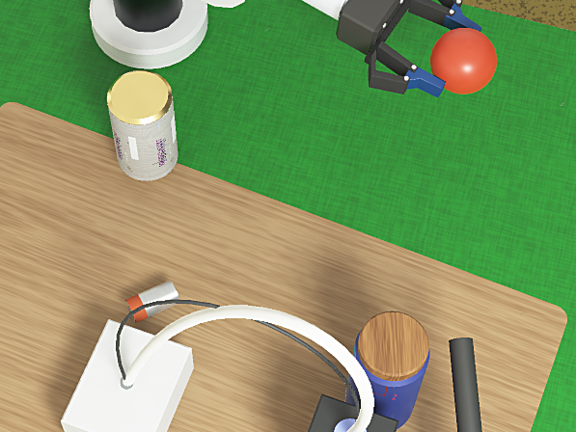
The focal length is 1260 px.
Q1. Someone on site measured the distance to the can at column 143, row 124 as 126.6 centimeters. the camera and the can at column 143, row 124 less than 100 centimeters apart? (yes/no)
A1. No

